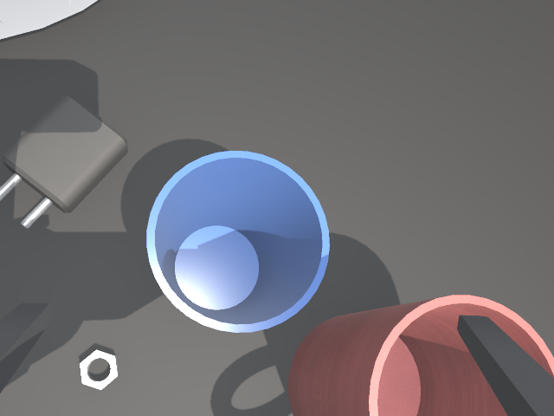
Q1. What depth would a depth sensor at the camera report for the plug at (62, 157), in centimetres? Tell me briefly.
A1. Approximately 26.3 centimetres.

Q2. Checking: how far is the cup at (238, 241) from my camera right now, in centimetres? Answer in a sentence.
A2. The cup at (238, 241) sits about 28.8 centimetres away.

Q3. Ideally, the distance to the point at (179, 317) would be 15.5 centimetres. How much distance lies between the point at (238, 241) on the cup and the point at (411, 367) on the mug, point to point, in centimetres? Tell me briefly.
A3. About 11.6 centimetres, straight-line.

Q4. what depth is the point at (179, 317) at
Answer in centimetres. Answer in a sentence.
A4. Its depth is about 27.6 centimetres.

